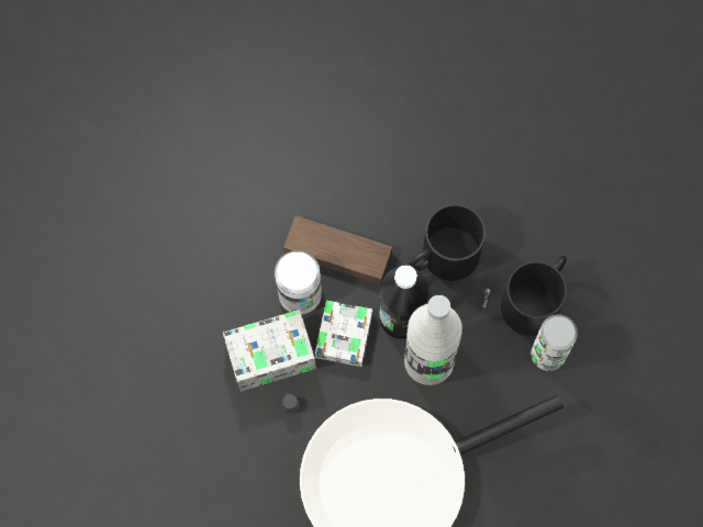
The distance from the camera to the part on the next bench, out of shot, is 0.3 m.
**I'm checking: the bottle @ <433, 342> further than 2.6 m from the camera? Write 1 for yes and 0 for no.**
0

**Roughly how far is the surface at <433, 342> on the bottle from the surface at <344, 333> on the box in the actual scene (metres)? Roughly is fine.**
0.2

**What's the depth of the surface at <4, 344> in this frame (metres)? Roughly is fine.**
2.3

